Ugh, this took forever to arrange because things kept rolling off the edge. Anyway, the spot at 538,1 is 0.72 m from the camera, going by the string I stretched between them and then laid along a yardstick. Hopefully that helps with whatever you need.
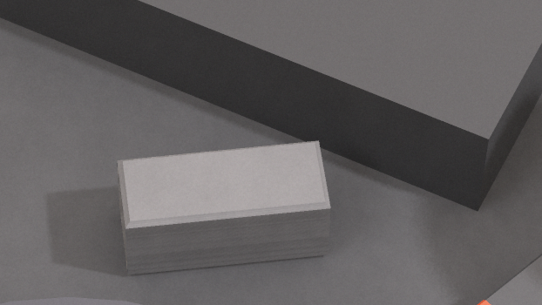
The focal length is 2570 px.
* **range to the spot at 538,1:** 0.72 m
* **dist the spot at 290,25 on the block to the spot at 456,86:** 0.049 m
